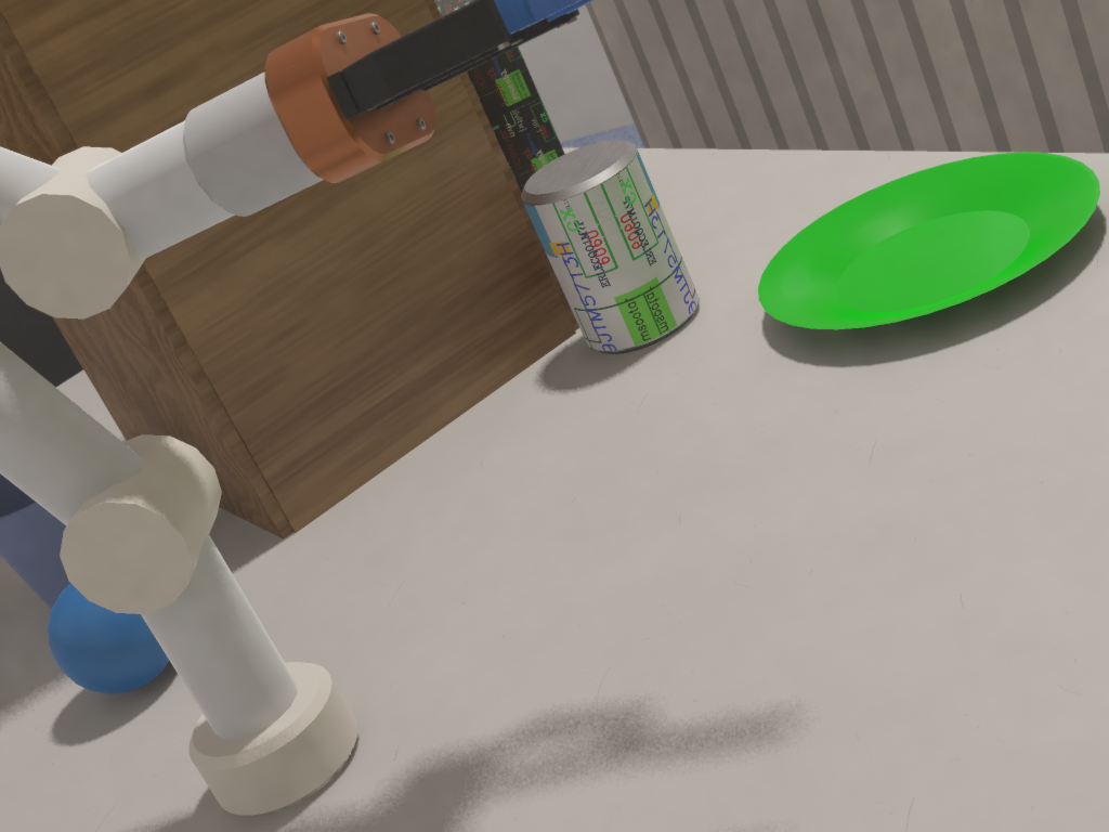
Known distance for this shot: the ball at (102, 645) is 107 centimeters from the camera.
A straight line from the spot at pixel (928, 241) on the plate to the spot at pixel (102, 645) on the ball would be 62 centimeters long.
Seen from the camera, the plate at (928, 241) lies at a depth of 120 centimeters.
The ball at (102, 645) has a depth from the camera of 107 centimeters.
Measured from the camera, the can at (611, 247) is 122 centimeters away.
